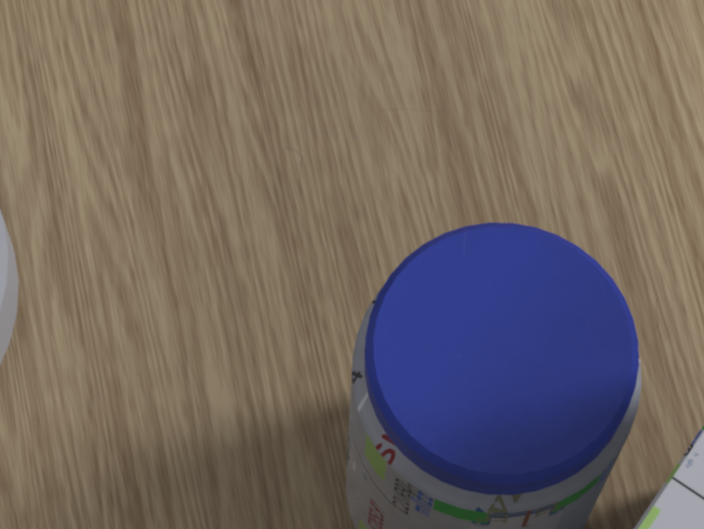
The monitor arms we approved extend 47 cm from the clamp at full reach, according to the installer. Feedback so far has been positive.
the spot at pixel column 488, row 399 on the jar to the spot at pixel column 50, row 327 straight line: 20 cm
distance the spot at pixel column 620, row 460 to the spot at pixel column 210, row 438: 13 cm
